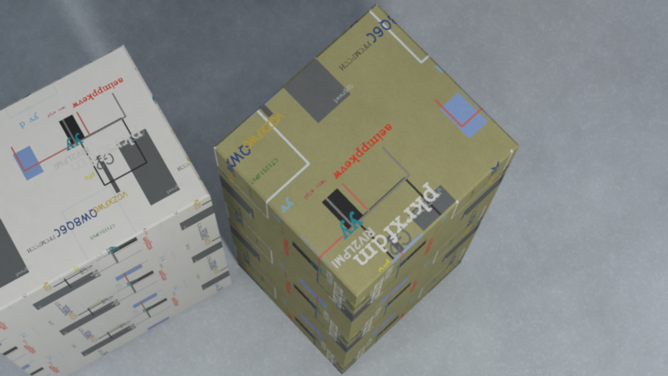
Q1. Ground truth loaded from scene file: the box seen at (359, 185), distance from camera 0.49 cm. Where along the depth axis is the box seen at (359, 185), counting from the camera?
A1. It looks closer to 0.49 m, so I'd double-check that 0.49 cm.

